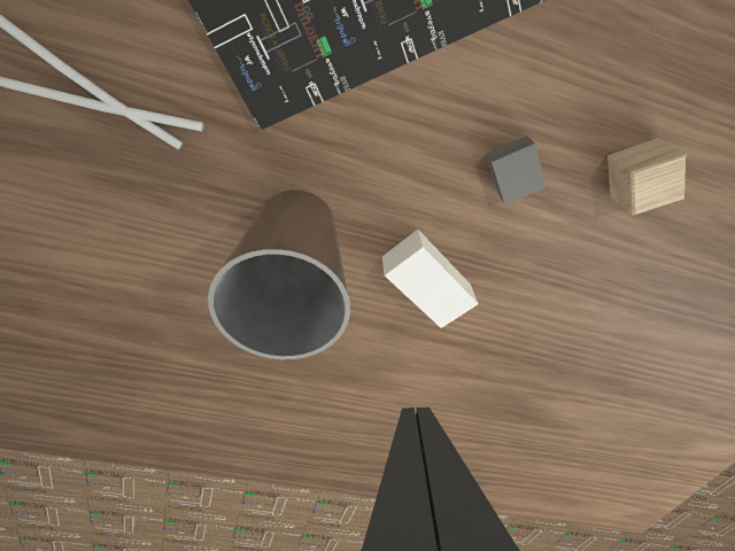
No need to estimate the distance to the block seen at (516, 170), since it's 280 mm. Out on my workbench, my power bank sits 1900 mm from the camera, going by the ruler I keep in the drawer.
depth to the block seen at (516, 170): 280 mm
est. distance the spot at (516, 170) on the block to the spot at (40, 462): 2023 mm
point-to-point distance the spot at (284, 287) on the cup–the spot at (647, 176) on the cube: 239 mm
